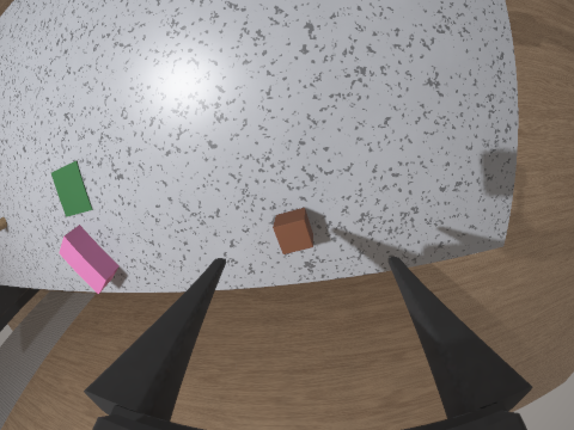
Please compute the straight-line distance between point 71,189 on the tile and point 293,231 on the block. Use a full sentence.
Going straight from point 71,189 on the tile to point 293,231 on the block covers 0.313 m.

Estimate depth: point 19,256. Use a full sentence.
The distance from the camera to point 19,256 is 0.359 m.

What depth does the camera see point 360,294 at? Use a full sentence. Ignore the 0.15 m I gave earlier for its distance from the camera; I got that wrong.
The distance from the camera to point 360,294 is 0.732 m.

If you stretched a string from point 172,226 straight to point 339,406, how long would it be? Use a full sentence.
Between point 172,226 and point 339,406, the distance is 0.462 m.

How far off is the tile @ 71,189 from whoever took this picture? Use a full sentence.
The z-distance from the camera to the tile @ 71,189 is 0.28 m.

